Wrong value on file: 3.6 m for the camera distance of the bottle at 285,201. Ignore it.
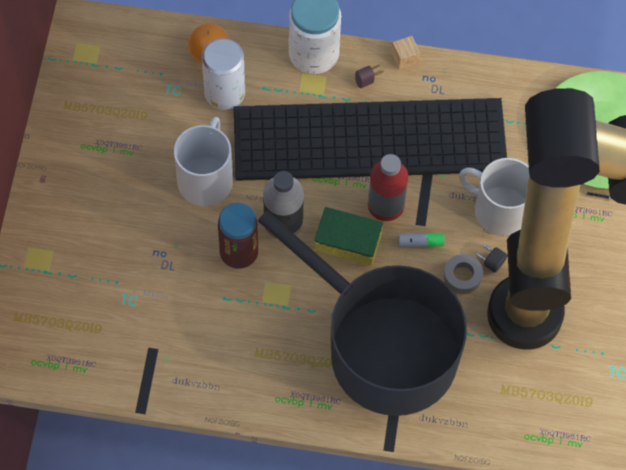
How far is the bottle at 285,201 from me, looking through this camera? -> 2.85 m
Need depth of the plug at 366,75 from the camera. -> 3.04 m
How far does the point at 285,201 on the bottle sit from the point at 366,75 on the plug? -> 0.31 m
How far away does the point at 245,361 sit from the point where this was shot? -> 2.86 m
